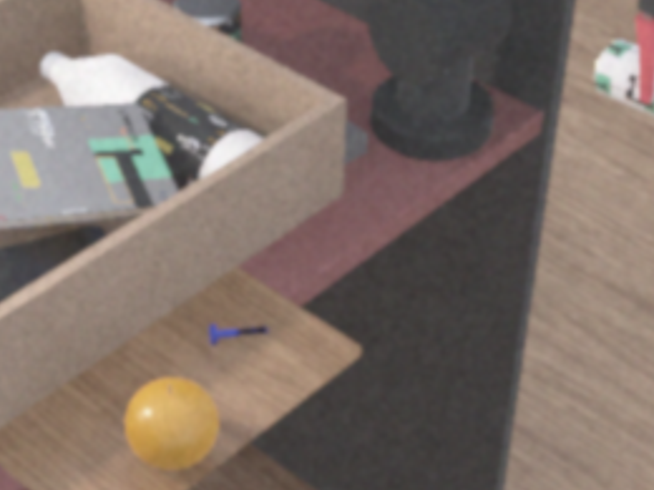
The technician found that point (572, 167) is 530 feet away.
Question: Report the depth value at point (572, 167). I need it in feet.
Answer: 530 feet can't be right. It looks like about 10.3 feet.

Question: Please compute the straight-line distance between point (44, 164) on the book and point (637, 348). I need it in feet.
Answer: 5.1 feet or so.

